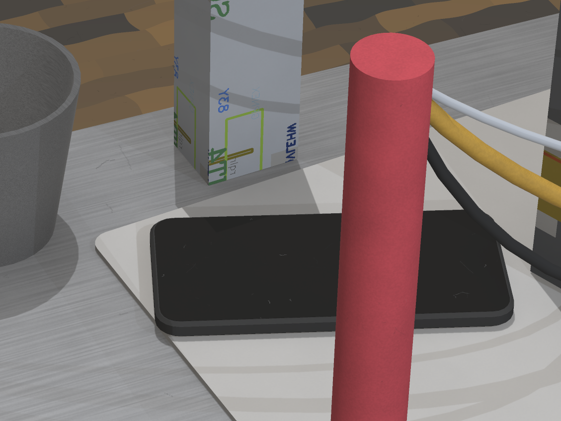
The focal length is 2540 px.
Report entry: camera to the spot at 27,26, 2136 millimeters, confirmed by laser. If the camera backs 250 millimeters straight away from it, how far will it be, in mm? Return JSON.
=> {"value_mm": 2386}
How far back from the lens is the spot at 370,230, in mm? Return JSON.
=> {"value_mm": 592}
